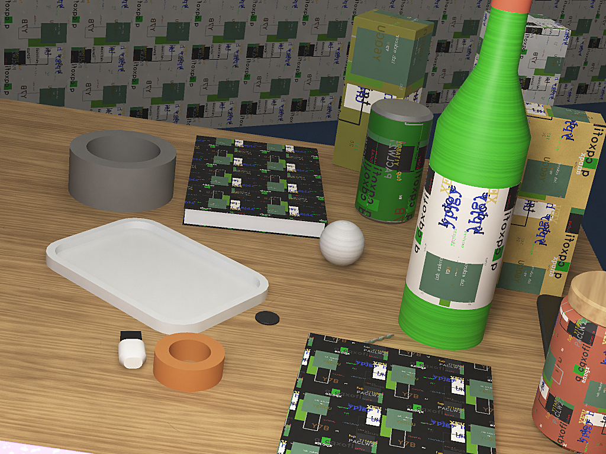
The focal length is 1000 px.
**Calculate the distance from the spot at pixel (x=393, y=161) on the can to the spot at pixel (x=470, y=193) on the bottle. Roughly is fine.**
roughly 25 centimetres

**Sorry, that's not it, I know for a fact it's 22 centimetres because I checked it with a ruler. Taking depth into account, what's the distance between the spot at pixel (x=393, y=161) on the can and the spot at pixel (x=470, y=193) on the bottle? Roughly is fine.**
22 centimetres

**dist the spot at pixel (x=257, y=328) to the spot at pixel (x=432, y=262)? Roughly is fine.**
roughly 14 centimetres

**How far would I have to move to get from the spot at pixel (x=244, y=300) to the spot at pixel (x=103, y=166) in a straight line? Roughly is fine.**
roughly 20 centimetres

